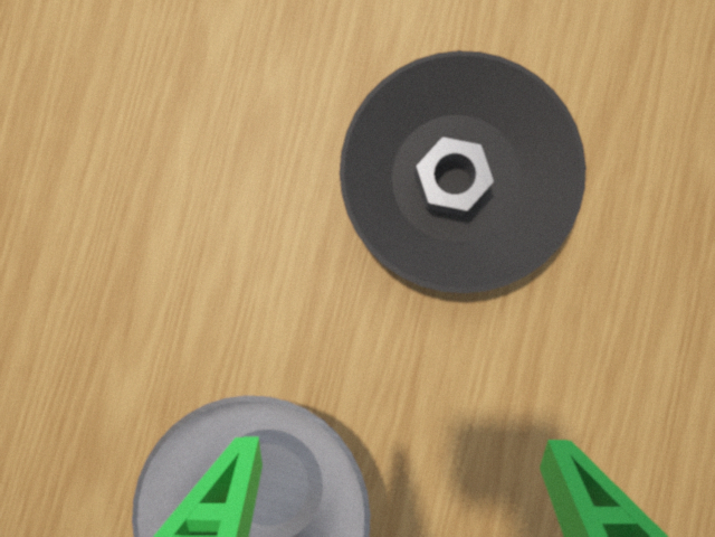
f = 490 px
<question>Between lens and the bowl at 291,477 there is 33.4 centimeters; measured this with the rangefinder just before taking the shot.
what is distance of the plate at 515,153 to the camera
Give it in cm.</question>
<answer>33.9 cm</answer>
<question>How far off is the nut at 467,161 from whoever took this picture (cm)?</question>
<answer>32.4 cm</answer>
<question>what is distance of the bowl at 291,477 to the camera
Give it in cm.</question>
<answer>33.4 cm</answer>
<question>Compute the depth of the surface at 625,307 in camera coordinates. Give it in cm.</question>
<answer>33.5 cm</answer>
